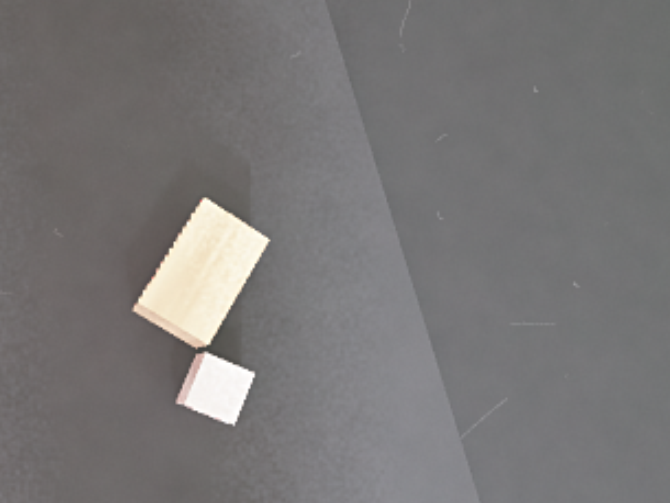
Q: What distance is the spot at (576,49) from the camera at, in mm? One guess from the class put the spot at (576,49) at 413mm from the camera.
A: 349 mm
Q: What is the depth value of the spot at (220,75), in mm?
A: 269 mm
